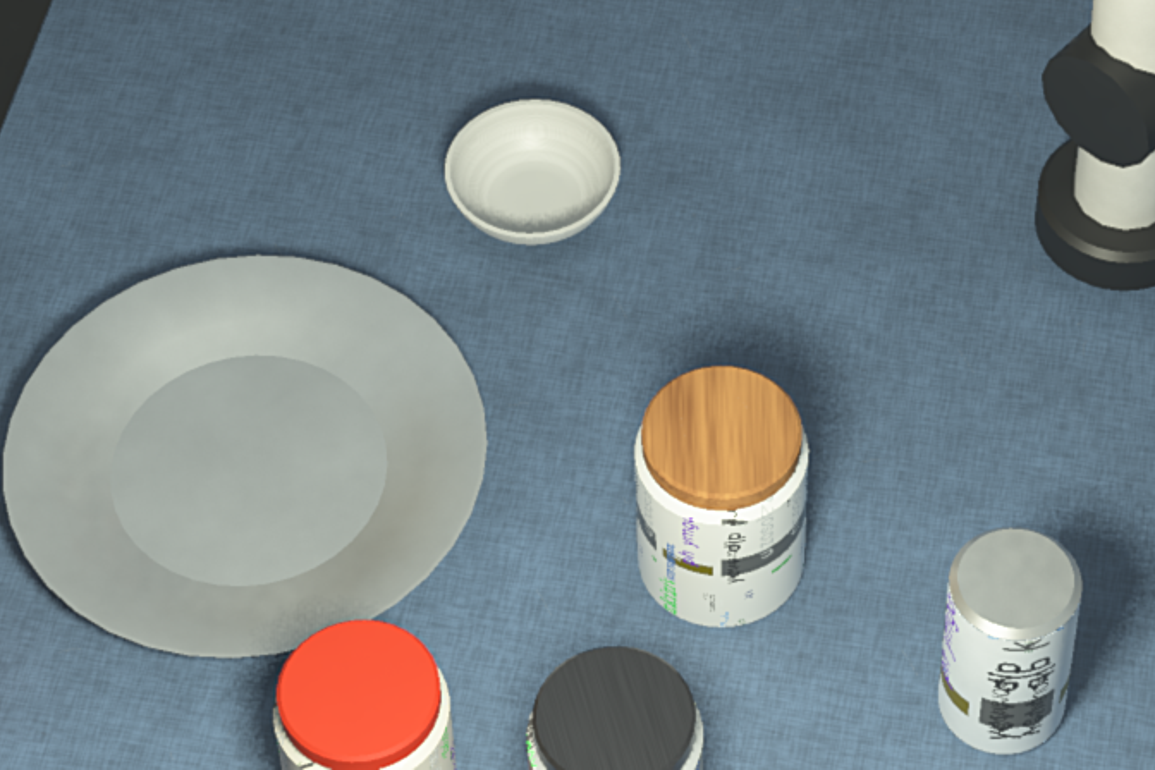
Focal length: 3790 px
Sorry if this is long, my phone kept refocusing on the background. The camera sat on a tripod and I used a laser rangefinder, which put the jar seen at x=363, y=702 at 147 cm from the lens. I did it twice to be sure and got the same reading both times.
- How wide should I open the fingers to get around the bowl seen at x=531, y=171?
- 8 cm
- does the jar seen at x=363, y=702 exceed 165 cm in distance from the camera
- Nope
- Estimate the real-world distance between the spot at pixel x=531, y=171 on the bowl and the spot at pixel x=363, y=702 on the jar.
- 33 cm
